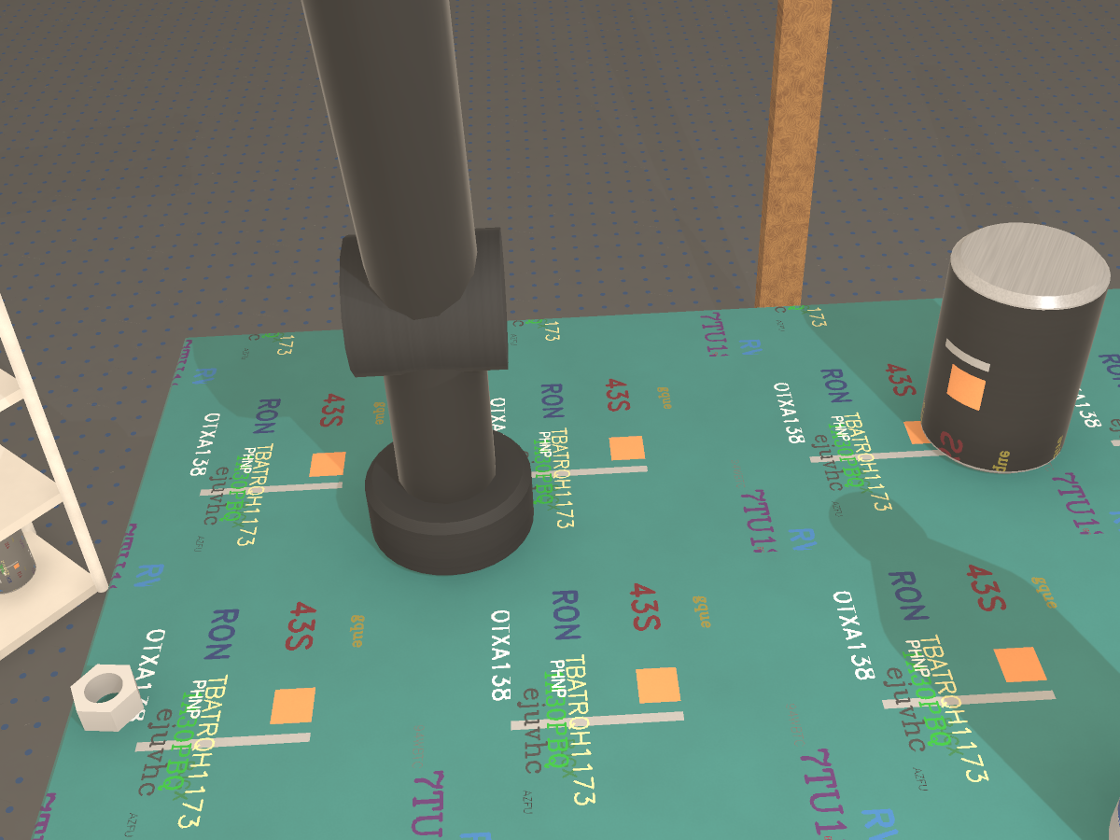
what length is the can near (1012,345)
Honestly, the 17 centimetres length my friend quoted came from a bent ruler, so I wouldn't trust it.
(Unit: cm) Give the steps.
Depth ≈ 64.8 cm
Edge pixels: (973, 468), (1042, 225)
Apparent size = √((1042 - 973)² + (468 - 225)²) = 253 px
Focal length ≈ 1280 px
Physical size = depth × apparent size / focal length = 64.8 × 253 / 1280 = 12.8 cm
